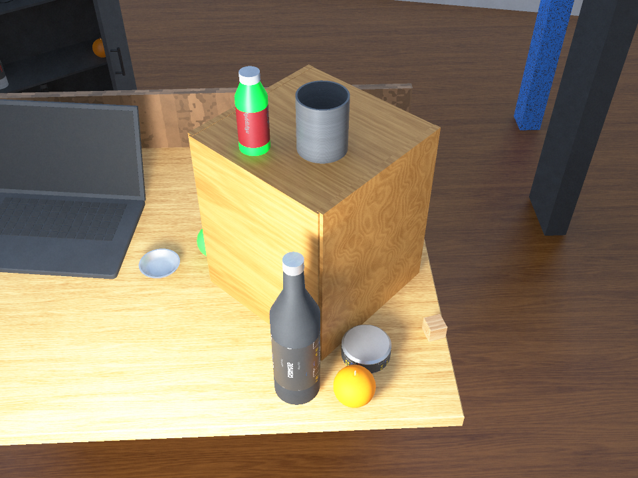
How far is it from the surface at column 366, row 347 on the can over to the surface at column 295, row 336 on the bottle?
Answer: 8.1 in.
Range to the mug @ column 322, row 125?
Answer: 40 in.
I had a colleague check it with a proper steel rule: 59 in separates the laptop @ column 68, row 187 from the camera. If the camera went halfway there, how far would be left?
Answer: 29.5 in.
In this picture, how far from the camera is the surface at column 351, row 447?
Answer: 79.4 in.
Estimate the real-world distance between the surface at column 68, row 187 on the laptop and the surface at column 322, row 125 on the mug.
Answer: 28.4 in.
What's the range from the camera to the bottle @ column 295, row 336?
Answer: 40.5 in.
